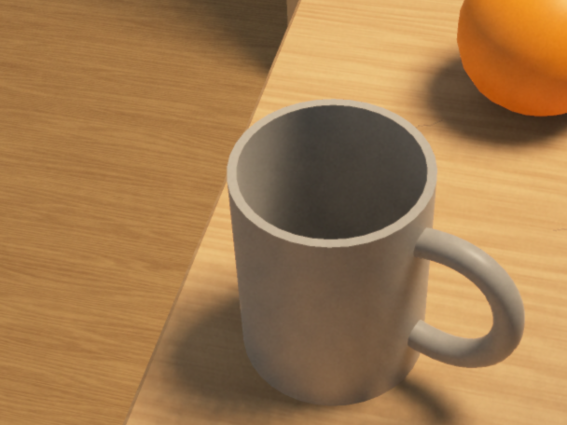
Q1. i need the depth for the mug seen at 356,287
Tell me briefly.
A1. 13.9 inches.

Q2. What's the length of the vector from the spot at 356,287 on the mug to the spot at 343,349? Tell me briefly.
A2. Estimated: 1.2 inches.

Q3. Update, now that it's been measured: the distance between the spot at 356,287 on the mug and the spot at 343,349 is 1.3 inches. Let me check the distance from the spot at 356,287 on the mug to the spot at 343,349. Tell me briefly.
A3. 1.3 inches

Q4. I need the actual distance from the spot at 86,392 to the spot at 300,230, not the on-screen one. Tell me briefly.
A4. It comes to 48.3 inches.

